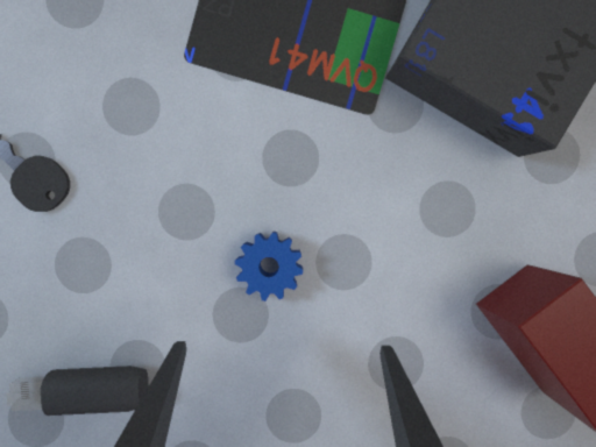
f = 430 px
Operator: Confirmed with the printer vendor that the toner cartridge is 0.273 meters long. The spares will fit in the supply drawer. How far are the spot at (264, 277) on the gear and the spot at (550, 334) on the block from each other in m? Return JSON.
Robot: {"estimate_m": 0.108}
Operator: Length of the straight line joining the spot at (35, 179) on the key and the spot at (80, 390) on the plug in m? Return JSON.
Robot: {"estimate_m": 0.091}
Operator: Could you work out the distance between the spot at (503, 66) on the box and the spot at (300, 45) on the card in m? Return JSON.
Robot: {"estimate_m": 0.082}
